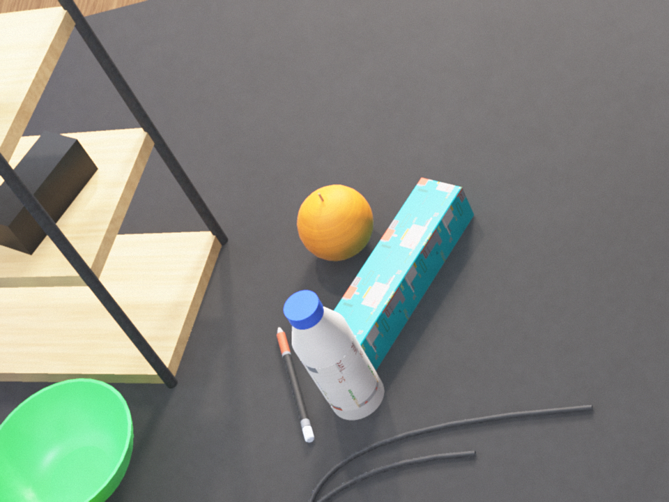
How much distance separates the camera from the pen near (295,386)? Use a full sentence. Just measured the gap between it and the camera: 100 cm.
The distance between the lens and the pen near (295,386) is 100 cm.

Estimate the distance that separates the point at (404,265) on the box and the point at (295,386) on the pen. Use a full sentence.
Going straight from the point at (404,265) on the box to the point at (295,386) on the pen covers 11.1 cm.

